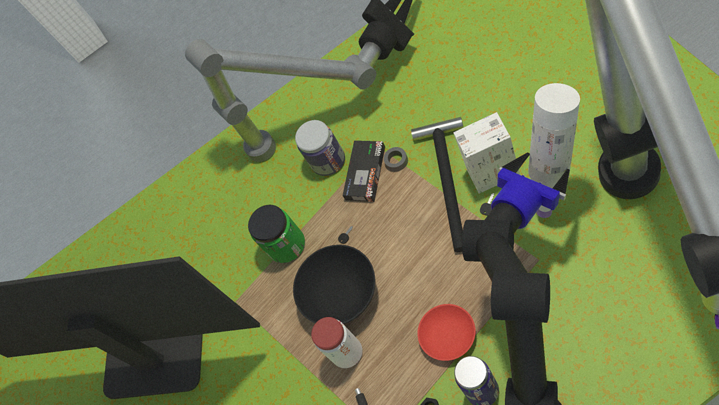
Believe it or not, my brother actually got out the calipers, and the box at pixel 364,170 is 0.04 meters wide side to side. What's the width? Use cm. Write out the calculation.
True size ≈ 4.0 cm (given)
No estimate is needed, so the answer is 4.0 cm.
